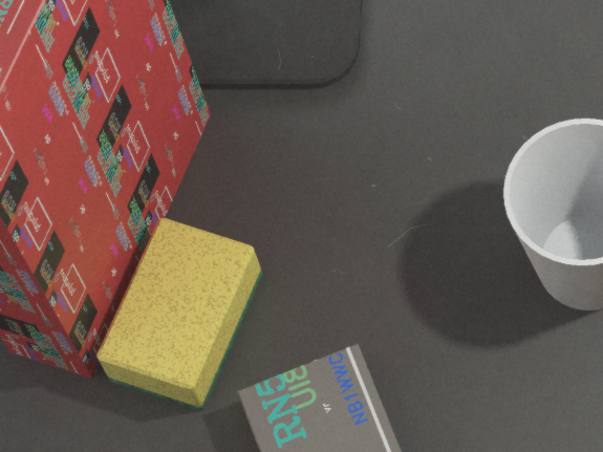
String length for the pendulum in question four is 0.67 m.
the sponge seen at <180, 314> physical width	0.06 m
